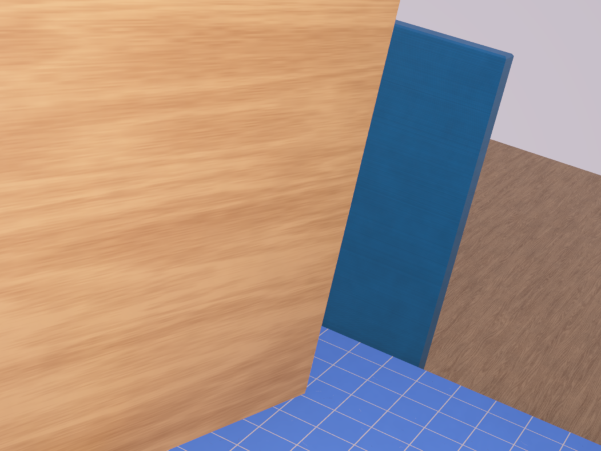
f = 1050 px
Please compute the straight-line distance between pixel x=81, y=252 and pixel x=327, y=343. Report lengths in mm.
About 495 mm
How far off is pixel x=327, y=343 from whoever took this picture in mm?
About 1217 mm
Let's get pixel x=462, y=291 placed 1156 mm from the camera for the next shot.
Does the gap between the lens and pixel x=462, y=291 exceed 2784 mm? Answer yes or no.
Yes
